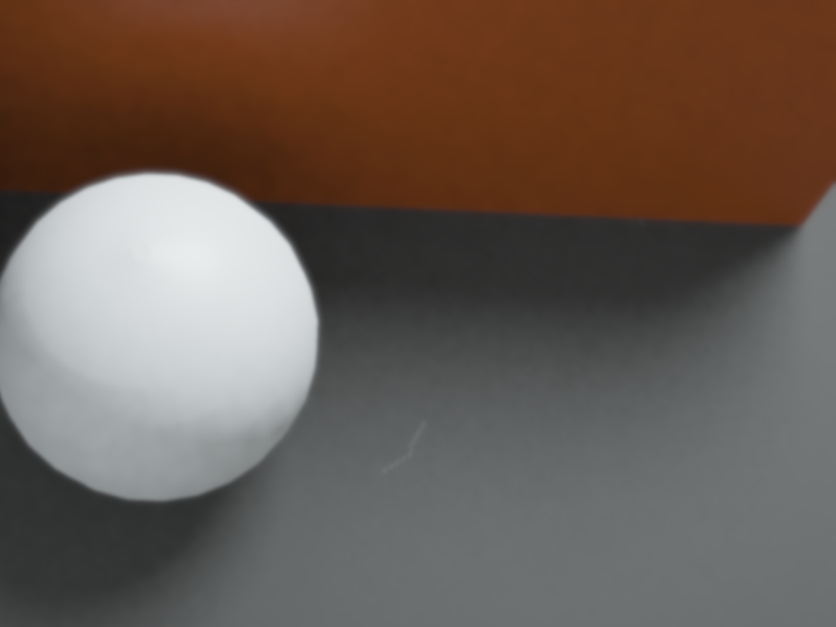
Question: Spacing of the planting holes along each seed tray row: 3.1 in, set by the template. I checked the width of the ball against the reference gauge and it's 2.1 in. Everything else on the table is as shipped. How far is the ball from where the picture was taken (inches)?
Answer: Roughly 6.9 in.

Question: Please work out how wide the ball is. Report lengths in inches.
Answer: 2.1 in.

